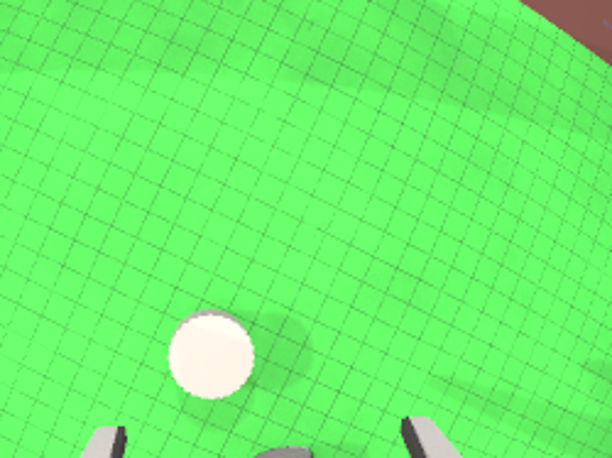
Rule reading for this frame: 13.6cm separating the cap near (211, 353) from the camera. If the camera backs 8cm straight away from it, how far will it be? 21.6cm.
